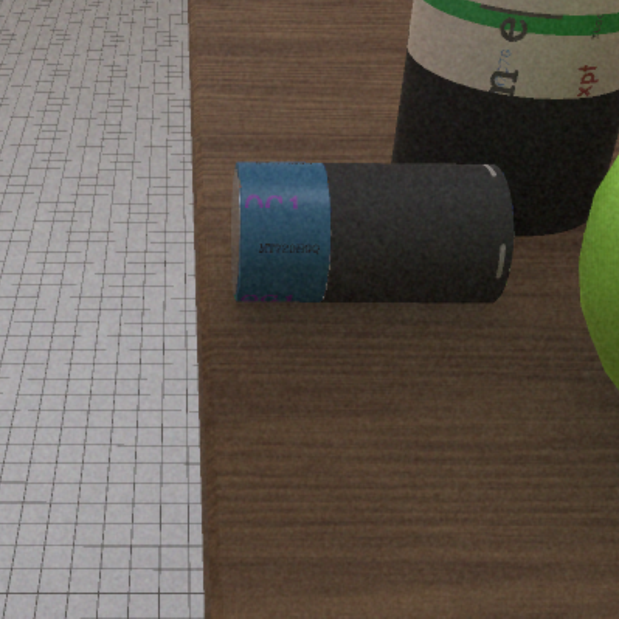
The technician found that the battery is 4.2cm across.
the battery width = 4.2cm
